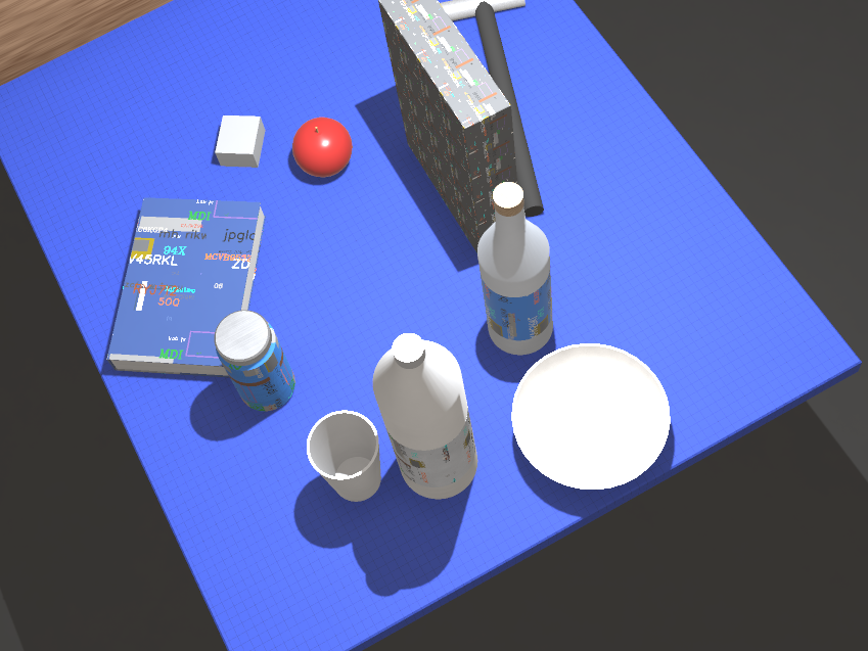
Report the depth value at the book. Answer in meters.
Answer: Approx. 1.68 m.
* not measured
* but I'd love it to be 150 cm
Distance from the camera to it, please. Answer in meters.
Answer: Approx. 1.68 m.
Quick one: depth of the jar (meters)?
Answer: Approx. 1.51 m.
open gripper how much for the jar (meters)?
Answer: Approx. 0.06 m.
